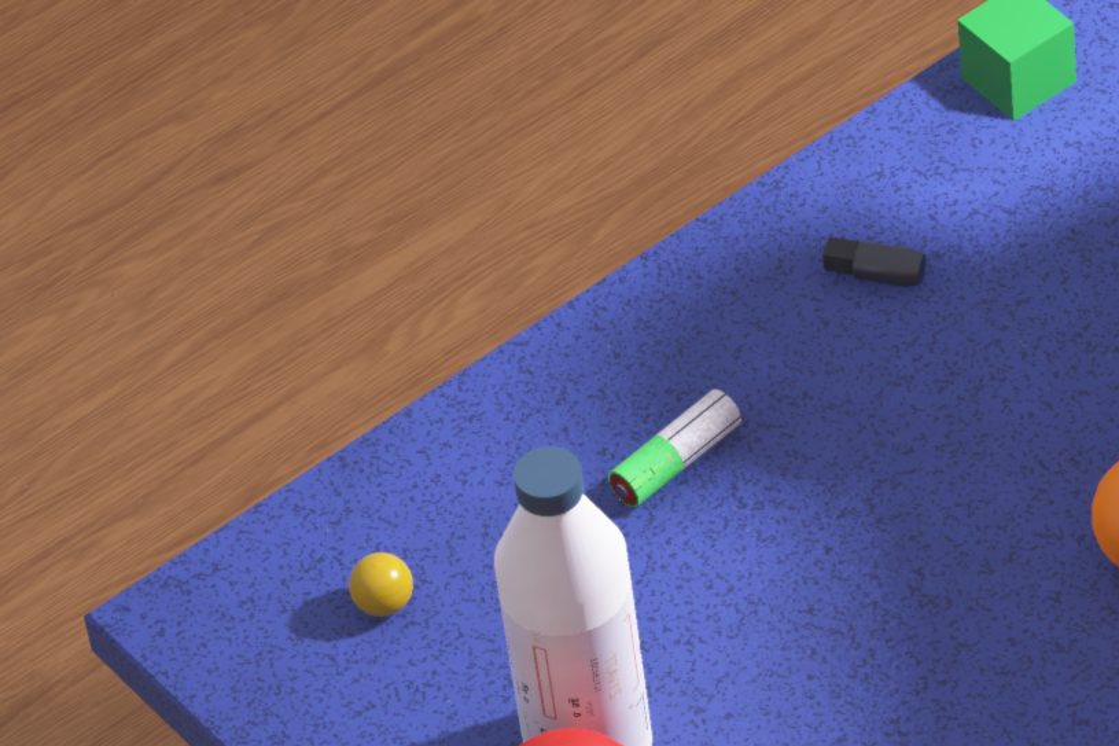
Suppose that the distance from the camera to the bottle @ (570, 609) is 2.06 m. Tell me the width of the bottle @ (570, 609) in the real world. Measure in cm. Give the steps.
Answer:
Distance ≈ 206.0 cm (given)
Endpoints: (503, 619), (632, 600)
Size in pixels = √((632 - 503)² + (619 - 600)²) = 130 px
Focal length ≈ 6160 px
Physical size = distance × size in pixels / focal length = 206.0 × 130 / 6160 = 4.3 cm
